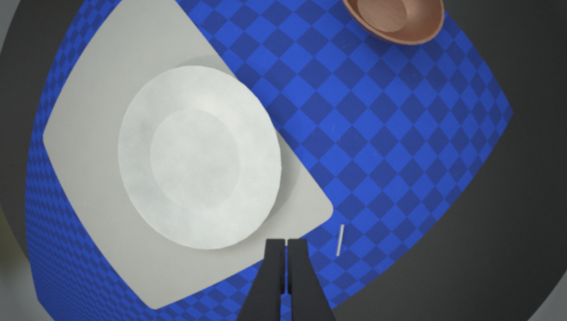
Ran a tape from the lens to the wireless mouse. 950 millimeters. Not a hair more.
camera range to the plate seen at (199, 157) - 222 millimeters
